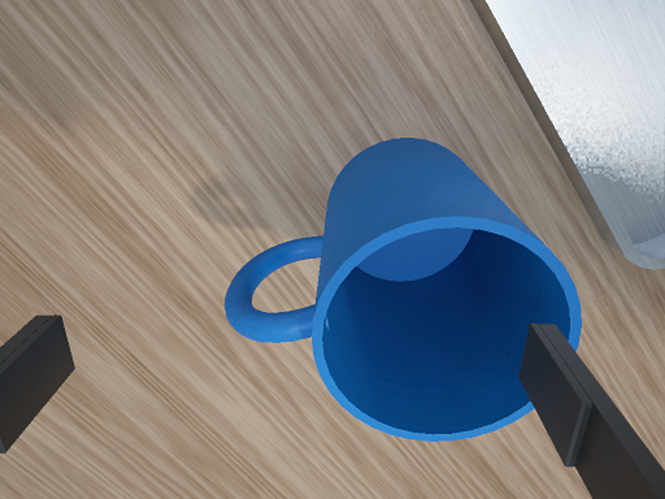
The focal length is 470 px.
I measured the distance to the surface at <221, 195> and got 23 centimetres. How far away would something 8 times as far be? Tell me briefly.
That would be 184 centimetres.
